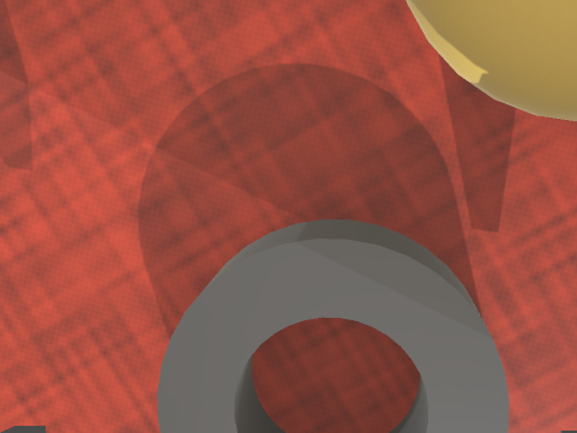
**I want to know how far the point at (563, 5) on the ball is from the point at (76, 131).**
approximately 9.2 cm

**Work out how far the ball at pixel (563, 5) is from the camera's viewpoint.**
approximately 8 cm

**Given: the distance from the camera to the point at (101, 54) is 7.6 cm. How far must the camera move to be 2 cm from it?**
5.6 cm

